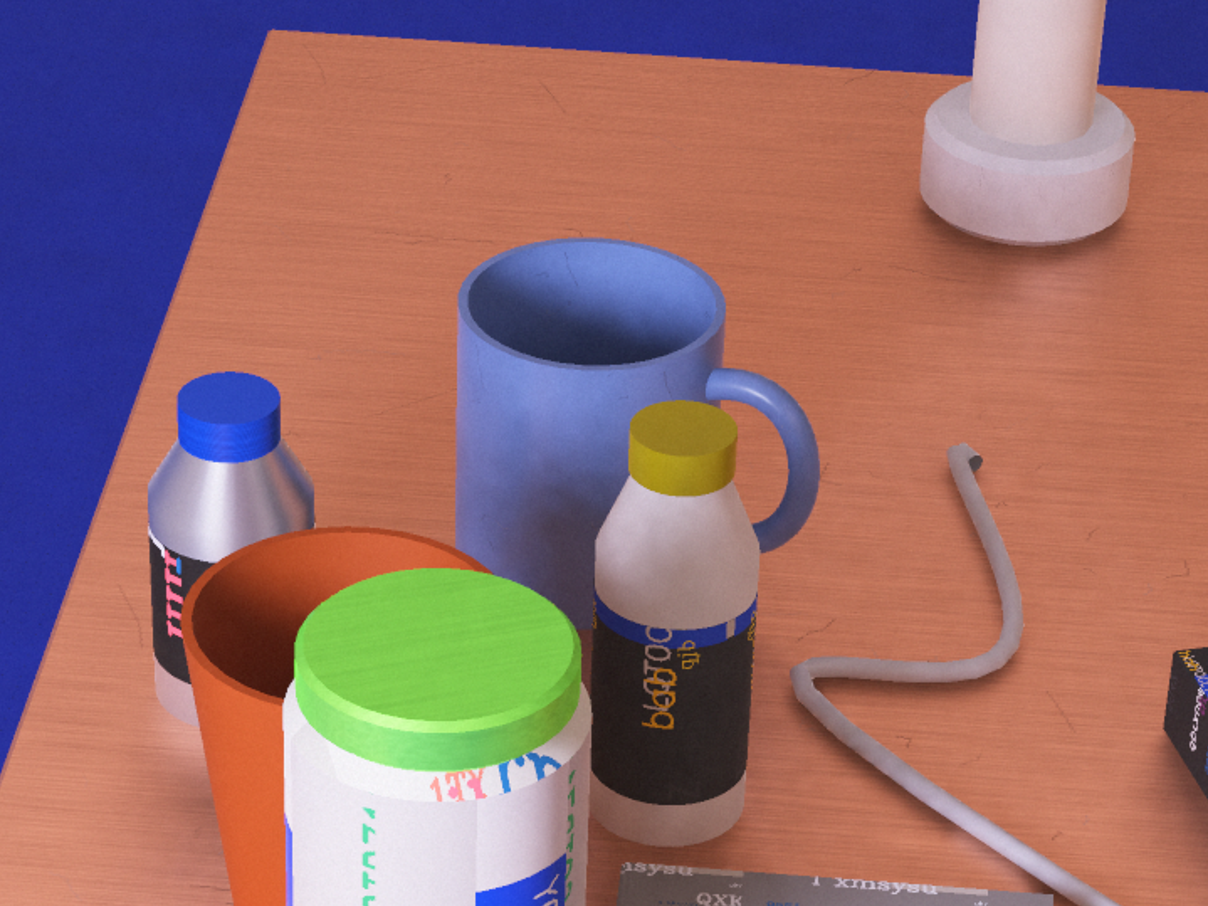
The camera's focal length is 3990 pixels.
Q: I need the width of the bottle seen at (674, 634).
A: Around 45 mm across.
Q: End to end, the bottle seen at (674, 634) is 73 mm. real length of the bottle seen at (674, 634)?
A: It's 73 mm long.
